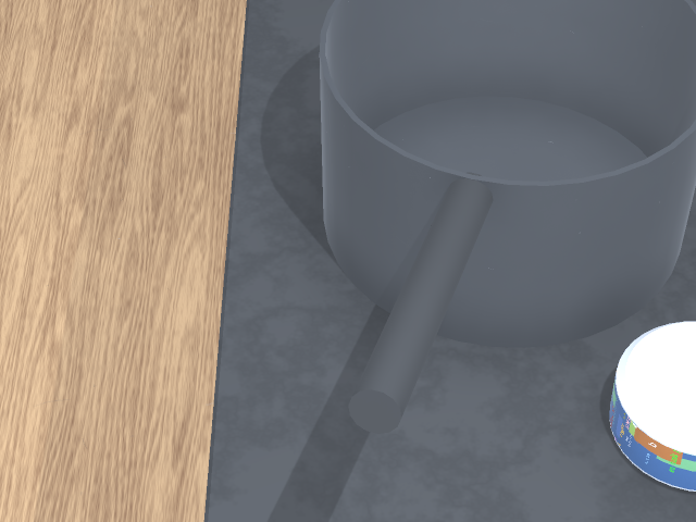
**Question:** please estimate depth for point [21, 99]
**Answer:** about 215.7 centimeters

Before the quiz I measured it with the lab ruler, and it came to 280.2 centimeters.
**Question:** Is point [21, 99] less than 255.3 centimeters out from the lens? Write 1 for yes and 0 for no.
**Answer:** 0

